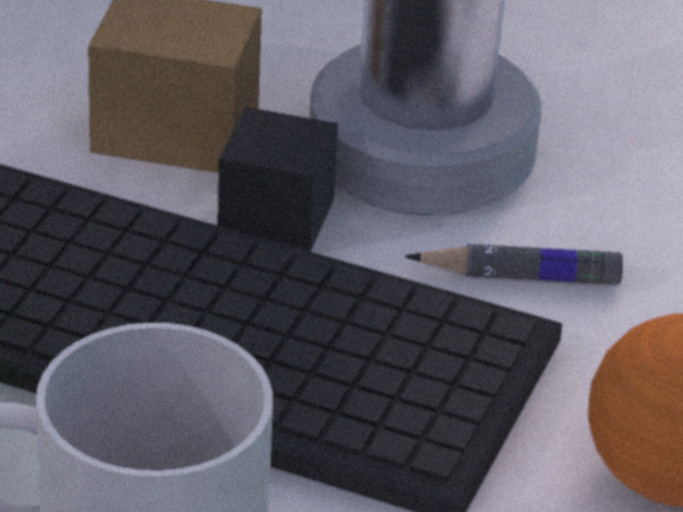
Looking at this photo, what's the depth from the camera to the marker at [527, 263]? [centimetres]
The depth is 115.3cm.
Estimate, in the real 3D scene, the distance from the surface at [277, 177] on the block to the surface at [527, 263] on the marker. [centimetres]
Roughly 11.9cm.
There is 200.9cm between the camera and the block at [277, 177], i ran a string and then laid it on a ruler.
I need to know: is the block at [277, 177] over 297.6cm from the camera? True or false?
False.
